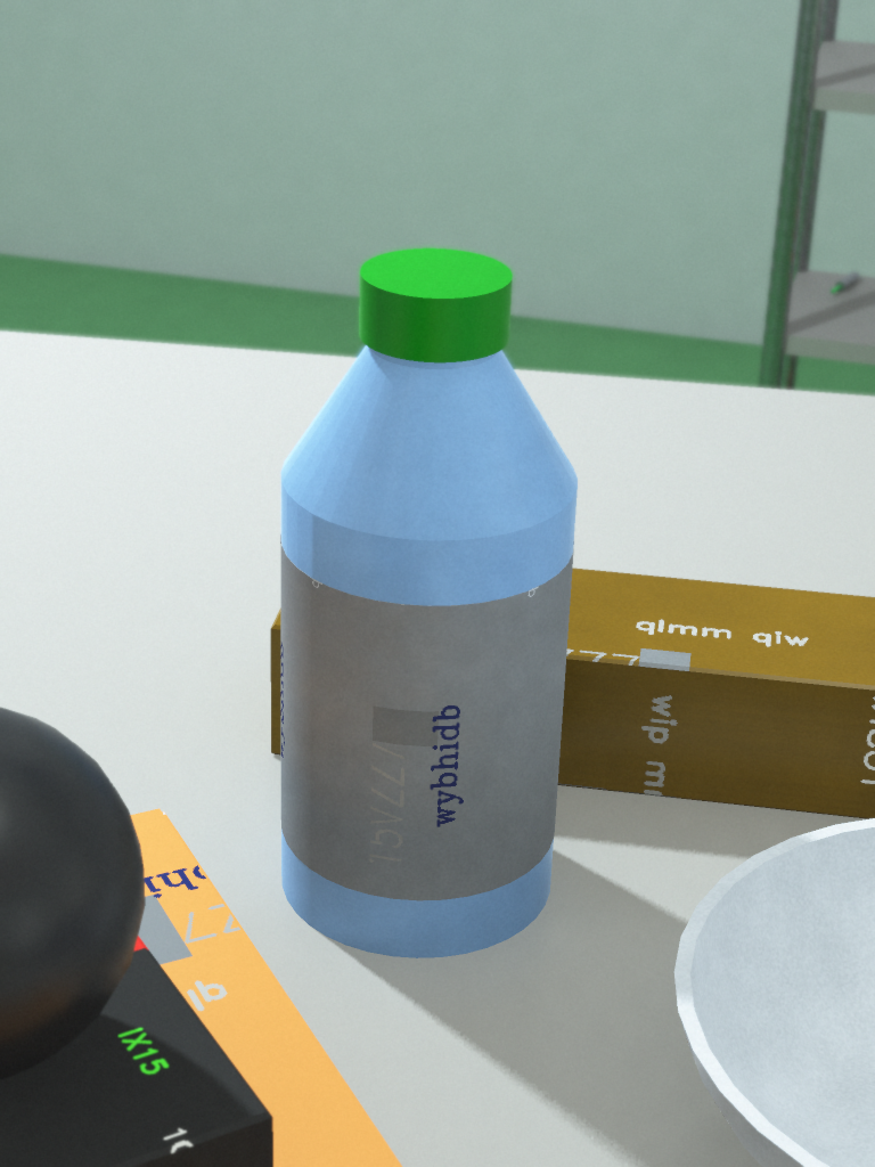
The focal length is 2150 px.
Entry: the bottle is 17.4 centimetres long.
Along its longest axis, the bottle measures 17.4 centimetres.
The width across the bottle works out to 6.9 centimetres.
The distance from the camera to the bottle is 49.3 centimetres.
